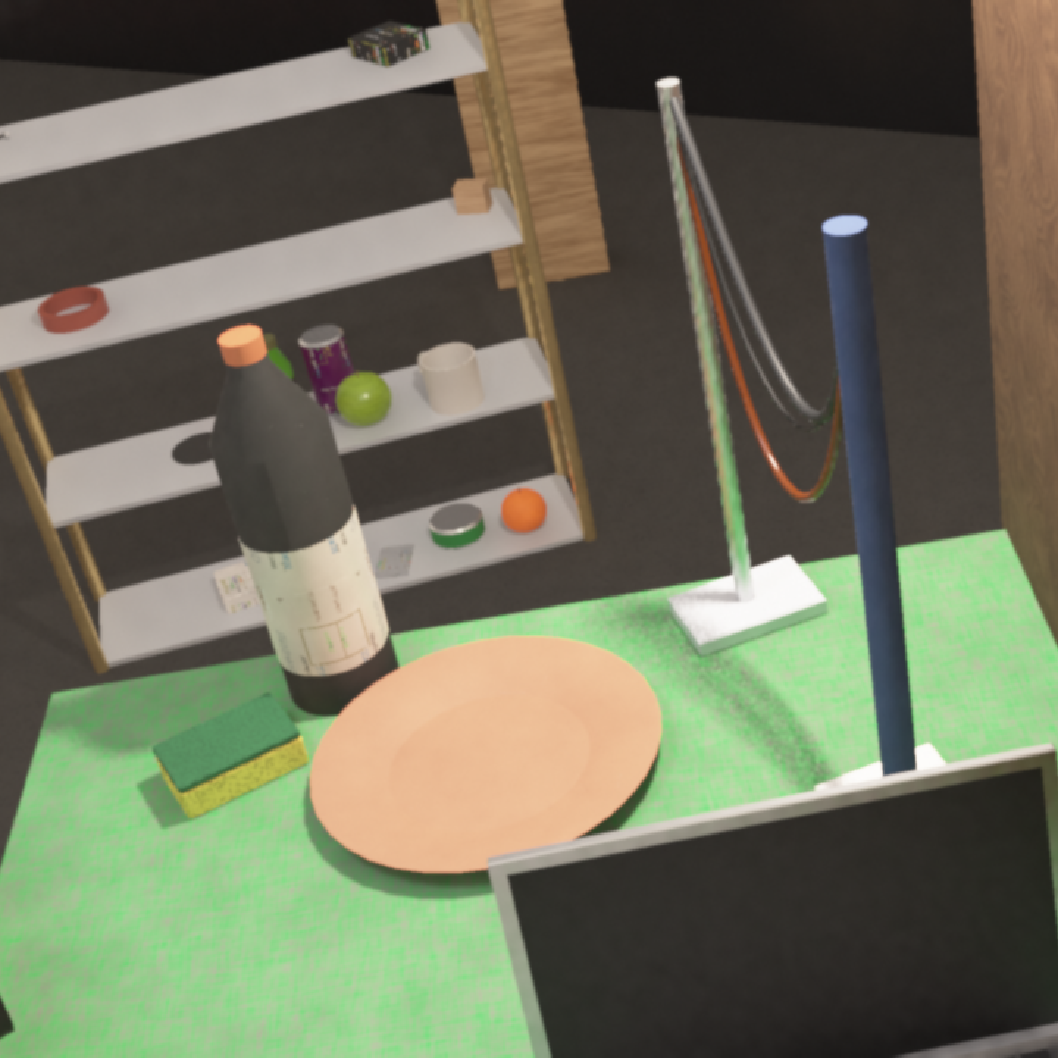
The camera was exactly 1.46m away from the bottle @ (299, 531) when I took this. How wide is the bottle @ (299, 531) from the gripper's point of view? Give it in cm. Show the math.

Distance from the camera ~ 146.0 cm, as given
Edges: (238, 537), (351, 500)
Span in pixels = sqrt((351 - 238)**2 + (537 - 500)**2) = 119 px
Focal length ~ 1880 px
Actual span = distance from the camera * span in pixels / focal length = 146.0 * 119 / 1880 = 9.2 cm
